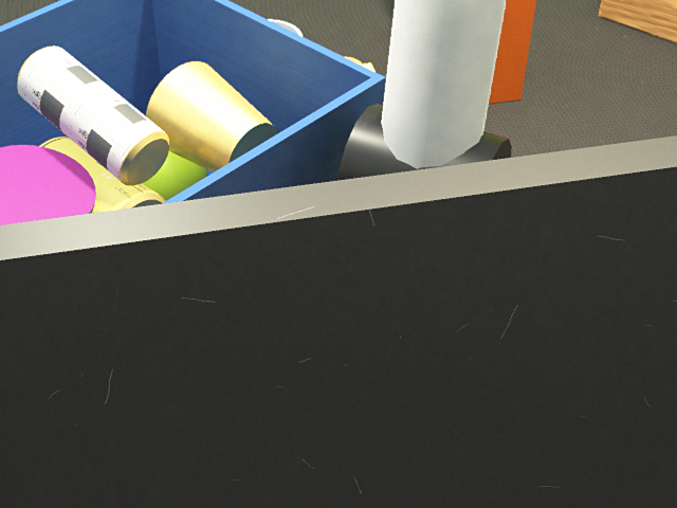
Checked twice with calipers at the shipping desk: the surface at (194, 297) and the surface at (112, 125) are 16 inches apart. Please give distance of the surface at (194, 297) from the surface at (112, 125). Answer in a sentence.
The straight-line distance between the surface at (194, 297) and the surface at (112, 125) is 16 inches.
